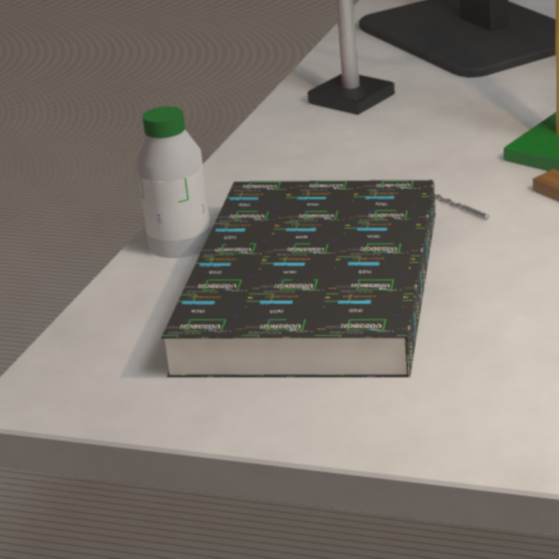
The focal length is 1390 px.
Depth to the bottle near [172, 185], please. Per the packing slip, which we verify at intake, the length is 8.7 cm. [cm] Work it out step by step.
True size ≈ 8.7 cm (as stated)
Opposite edges: (161, 106), (182, 257)
Size in the image = √((182 − 161)² + (257 − 106)²) = 152 px
Distance from the camera = focal length × true size / size in the image = 1390 × 8.7 / 152 = 79.6 cm
